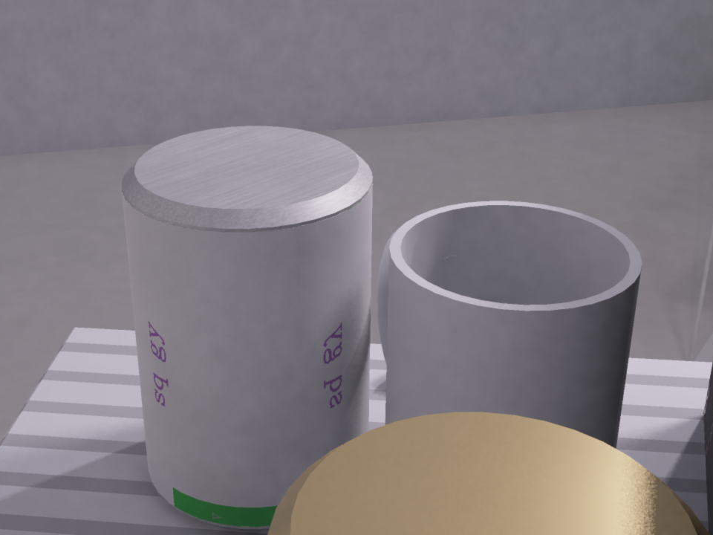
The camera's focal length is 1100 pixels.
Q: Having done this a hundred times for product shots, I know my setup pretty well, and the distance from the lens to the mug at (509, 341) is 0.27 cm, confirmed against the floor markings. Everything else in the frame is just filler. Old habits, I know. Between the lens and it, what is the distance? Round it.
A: It looks closer to 0.27 m, so I'd double-check that 0.27 cm.
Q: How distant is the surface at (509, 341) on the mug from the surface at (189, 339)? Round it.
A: approx. 0.09 m
